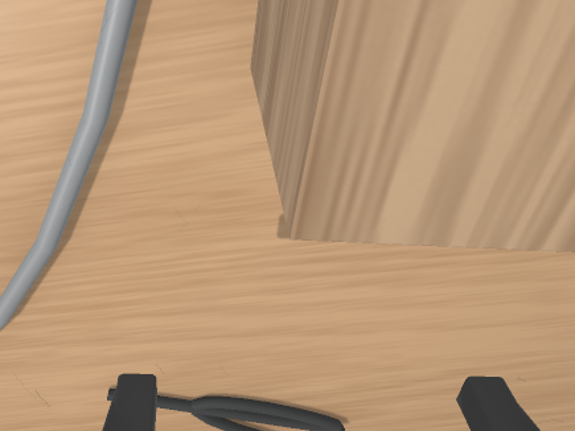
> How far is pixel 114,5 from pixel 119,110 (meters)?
0.028
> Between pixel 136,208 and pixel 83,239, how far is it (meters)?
0.02
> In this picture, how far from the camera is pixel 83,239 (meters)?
0.143
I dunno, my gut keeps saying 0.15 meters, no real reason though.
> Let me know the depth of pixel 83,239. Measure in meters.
0.143
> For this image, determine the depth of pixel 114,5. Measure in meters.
0.1
